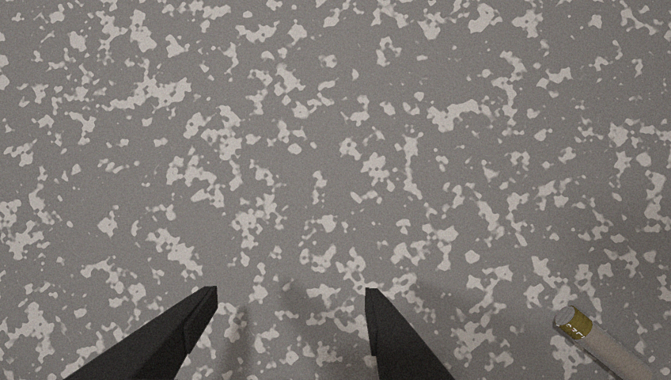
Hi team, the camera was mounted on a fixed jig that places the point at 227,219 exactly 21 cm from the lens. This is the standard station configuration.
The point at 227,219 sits 21 cm from the camera.
